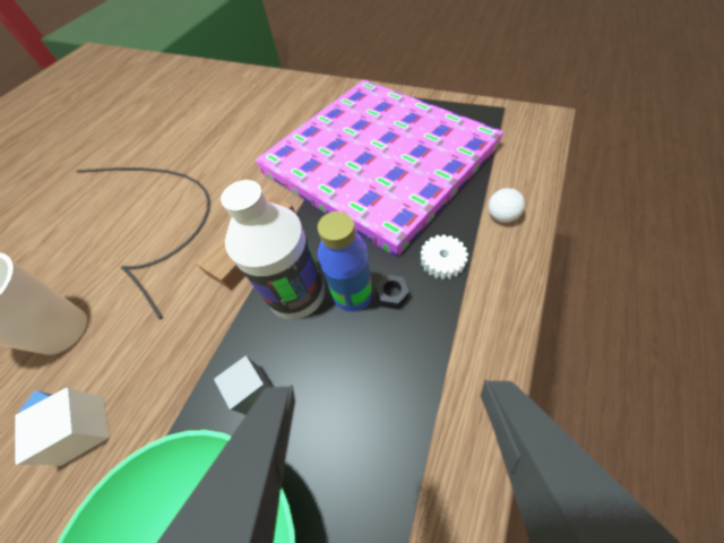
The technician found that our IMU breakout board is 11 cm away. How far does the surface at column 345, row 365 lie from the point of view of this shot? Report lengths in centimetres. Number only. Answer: 32.9
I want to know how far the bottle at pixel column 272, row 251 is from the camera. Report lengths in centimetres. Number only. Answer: 26.6
